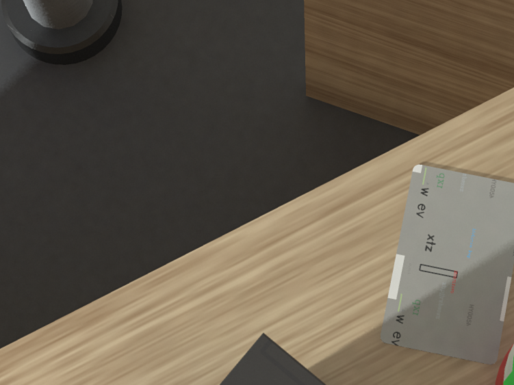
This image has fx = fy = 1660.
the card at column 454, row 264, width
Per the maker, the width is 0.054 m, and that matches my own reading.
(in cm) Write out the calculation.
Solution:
Real span ≈ 5.4 cm (from the question)
There's nothing to calculate: the width is 5.4 cm.
